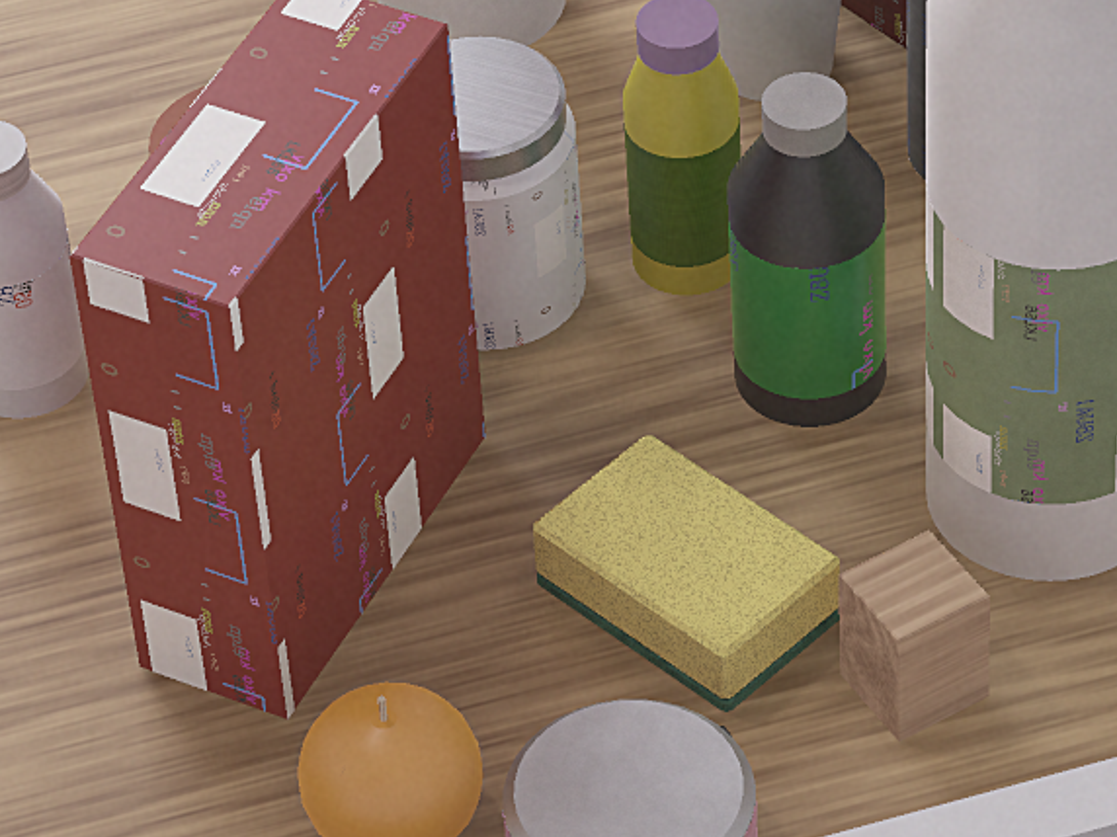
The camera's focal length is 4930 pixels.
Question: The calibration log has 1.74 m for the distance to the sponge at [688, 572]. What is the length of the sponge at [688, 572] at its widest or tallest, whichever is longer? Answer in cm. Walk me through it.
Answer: Distance = 174.0 cm, as given
Opposite edges: (572, 492), (801, 649)
Size in pixels = √((801 - 572)² + (649 - 492)²) = 278 px
Actual size = distance · size in pixels / focal length = 174.0 · 278 / 4930 = 9.8 cm
